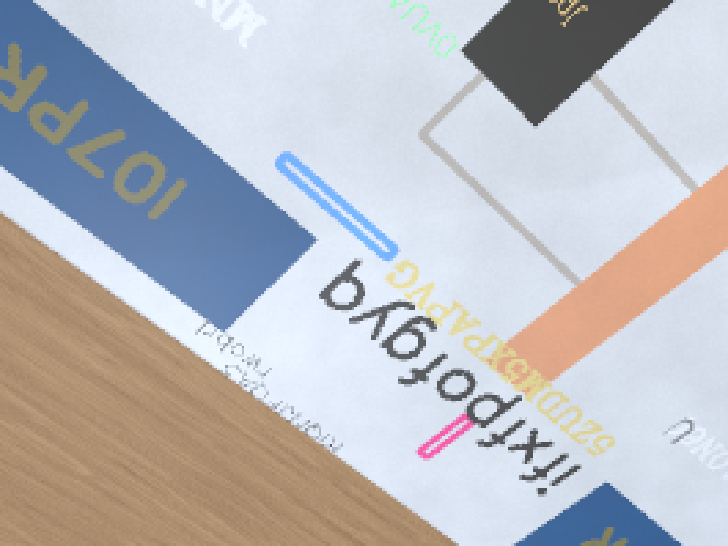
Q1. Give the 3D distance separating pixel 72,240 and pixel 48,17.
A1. roughly 6.1 cm

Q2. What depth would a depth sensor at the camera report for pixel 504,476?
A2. It's about 31.5 cm away.

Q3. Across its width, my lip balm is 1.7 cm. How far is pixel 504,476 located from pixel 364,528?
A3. That's roughly 107.1 cm.

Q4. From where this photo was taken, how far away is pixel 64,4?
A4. Roughly 24.2 cm from the viewpoint.

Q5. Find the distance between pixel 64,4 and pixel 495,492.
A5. Close to 19.7 cm.

